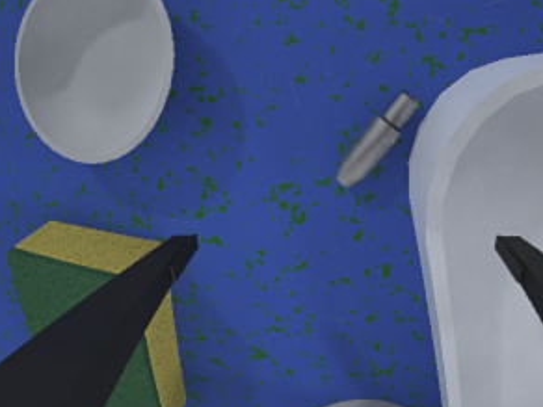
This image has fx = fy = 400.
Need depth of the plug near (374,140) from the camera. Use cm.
The camera sees the plug near (374,140) at a depth of 14.3 cm.
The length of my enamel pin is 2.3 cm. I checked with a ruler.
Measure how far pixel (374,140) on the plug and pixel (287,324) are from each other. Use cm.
A straight line from pixel (374,140) on the plug to pixel (287,324) would be 10.4 cm long.
